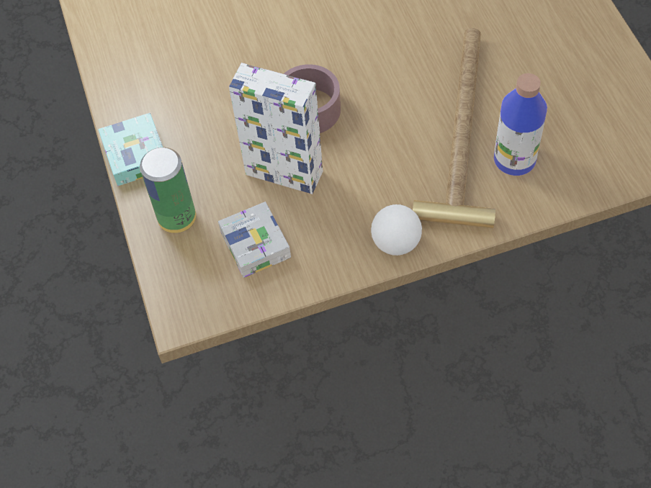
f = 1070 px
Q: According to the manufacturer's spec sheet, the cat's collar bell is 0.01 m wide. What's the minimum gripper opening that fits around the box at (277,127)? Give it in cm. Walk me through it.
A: Depth ≈ 140.1 cm
Opposite edges: (237, 131), (318, 125)
Apparent size = sqrt((318 - 237)^2 + (131 - 125)^2) = 81 px
Real size = depth * apparent size / focal length = 140.1 * 81 / 1070 = 10.6 cm
